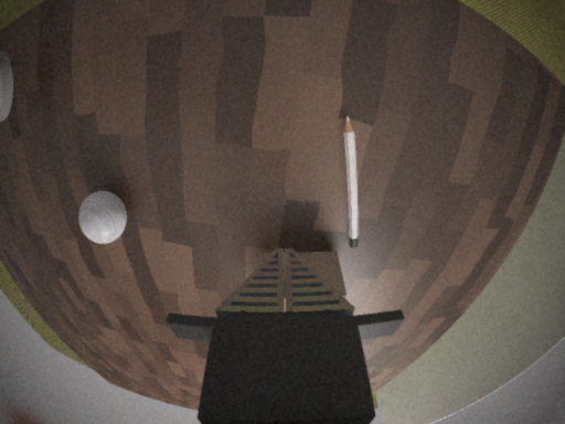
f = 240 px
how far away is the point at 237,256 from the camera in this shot Around 22.8 cm.
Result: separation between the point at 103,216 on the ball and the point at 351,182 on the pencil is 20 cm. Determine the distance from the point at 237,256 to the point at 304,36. Around 19.3 cm.
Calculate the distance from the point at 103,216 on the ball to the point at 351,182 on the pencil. 20 cm.
